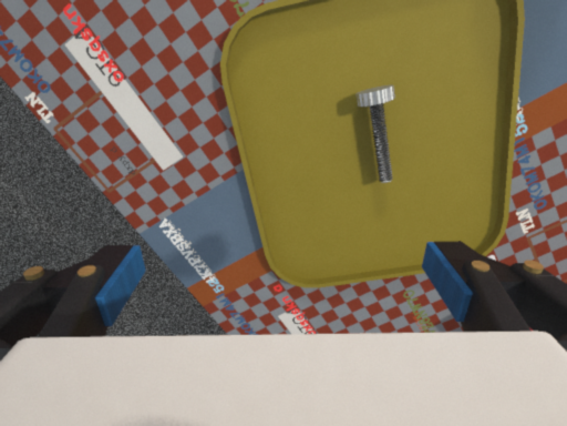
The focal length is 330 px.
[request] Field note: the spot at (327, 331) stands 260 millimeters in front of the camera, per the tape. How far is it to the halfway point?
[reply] That would be 130 millimeters.
